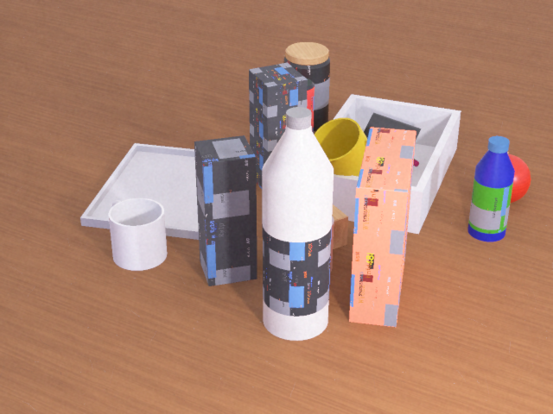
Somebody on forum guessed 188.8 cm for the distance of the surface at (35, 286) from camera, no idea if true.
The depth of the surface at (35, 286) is 136.4 cm.
